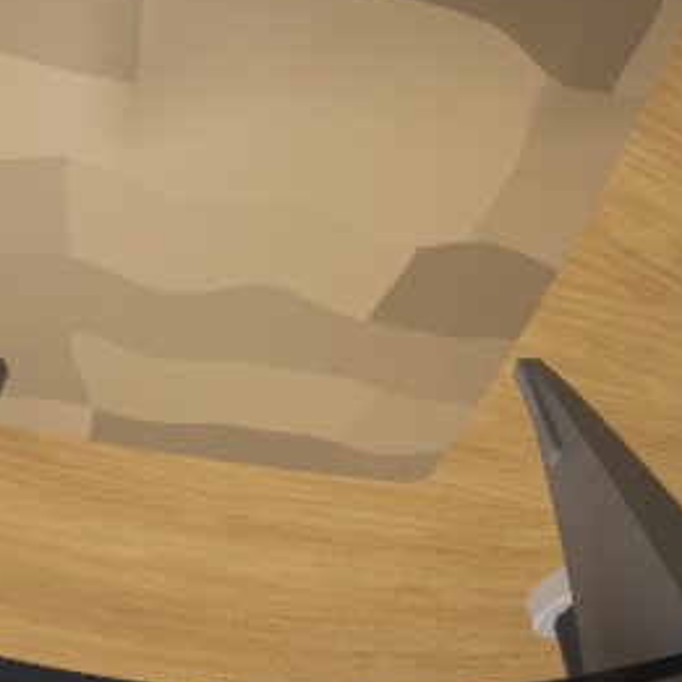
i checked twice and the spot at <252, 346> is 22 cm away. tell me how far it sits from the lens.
22 cm
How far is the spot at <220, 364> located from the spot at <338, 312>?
about 4.6 cm
